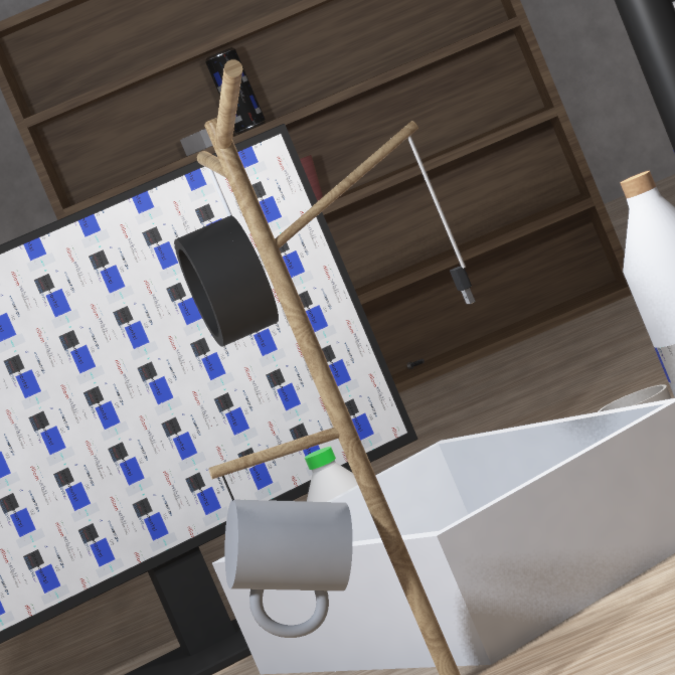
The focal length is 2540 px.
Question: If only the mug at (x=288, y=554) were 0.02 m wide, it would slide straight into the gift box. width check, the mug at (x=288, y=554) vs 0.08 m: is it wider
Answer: yes

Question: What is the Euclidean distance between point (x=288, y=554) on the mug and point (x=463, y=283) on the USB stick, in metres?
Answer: 0.25 m

